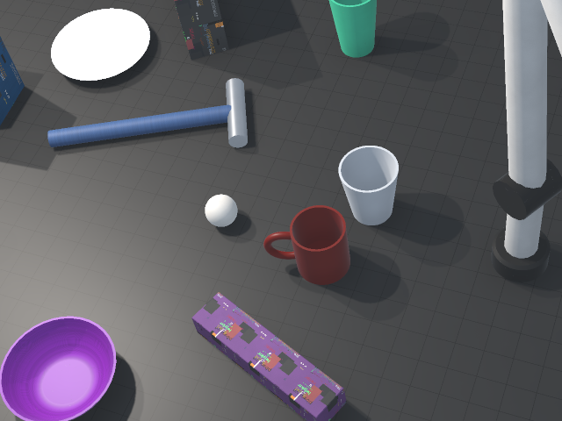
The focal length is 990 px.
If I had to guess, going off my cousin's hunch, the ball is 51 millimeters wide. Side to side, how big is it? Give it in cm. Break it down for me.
Depth ≈ 128.6 cm
Edge pixels: (205, 210), (236, 210)
Apparent size = 236 − 205 = 31 px
True size = depth × apparent size / focal length = 128.6 × 31 / 990 = 4.0 cm
